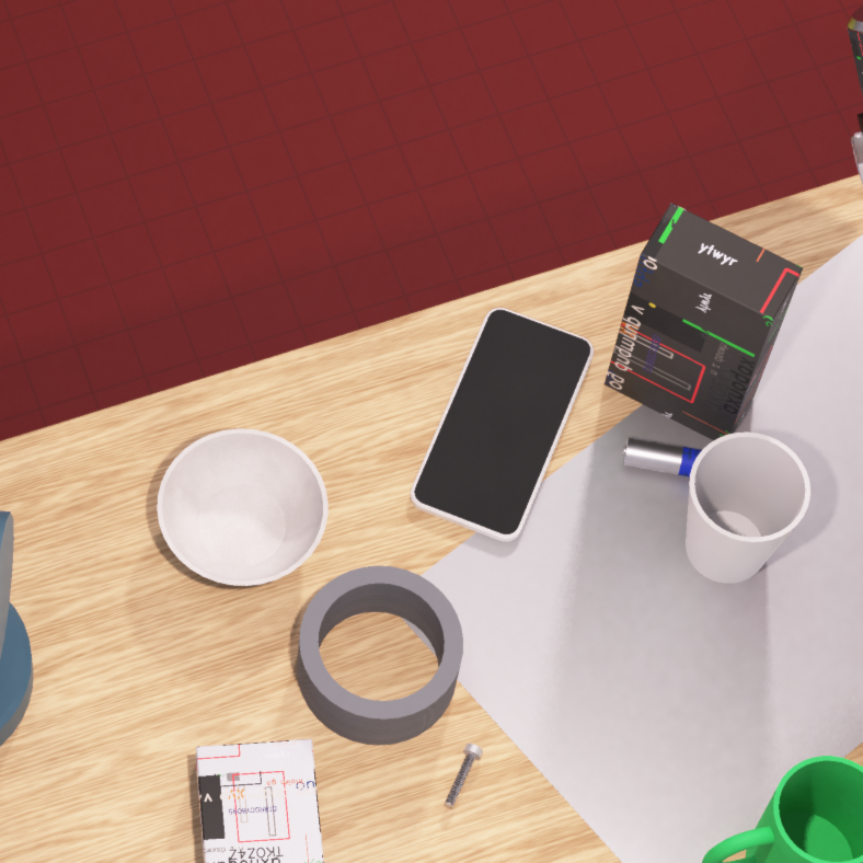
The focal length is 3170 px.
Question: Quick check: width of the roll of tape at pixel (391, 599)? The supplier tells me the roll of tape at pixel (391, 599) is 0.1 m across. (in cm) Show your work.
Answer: Physical size ≈ 10.0 cm (from the question)
So the width is 10.0 cm.
